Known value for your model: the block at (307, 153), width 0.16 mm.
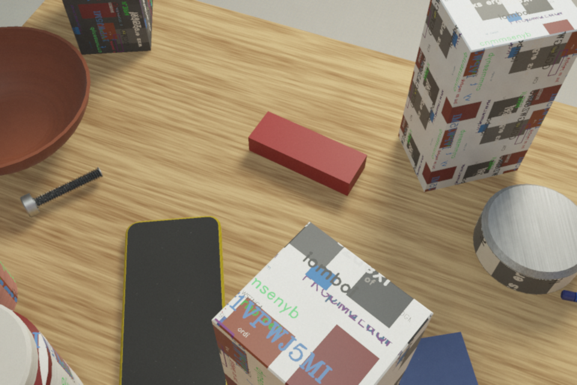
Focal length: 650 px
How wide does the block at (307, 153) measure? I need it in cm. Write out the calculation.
0.16 mm can't be right, so I'll go by the picture.
Depth: about 56.3 cm
Opposite edges: (297, 172), (315, 132)
Size in pixels = sqrt((315 - 297)^2 + (172 - 132)^2) = 44 px
Physical size = depth * size in pixels / focal length = 56.3 * 44 / 650 = 3.8 cm
